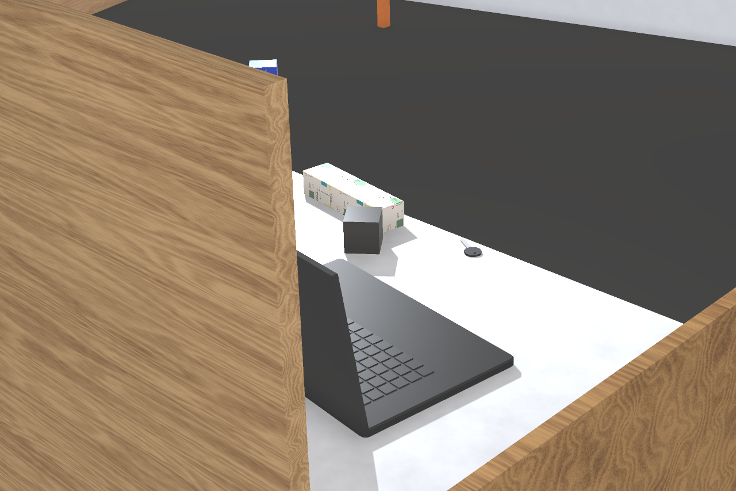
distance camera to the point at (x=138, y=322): 1.02 m
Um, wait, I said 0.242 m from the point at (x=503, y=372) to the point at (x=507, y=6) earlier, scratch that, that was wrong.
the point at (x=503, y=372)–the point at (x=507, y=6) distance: 3.948 m
